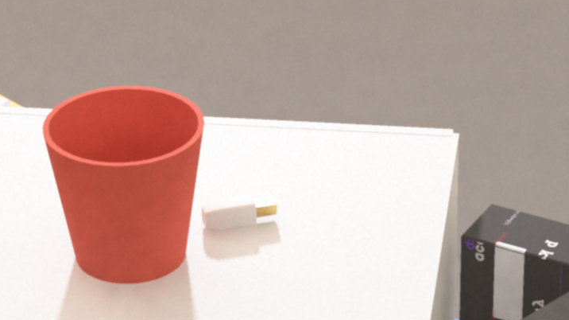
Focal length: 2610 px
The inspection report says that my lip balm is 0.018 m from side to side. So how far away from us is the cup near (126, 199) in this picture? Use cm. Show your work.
Physical span ≈ 7.1 cm
Edges: (53, 173), (194, 194)
Span in pixels = sqrt((194 - 53)^2 + (194 - 173)^2) = 143 px
Depth = focal length * physical span / span in pixels = 2610 * 7.1 / 143 = 129.6 cm
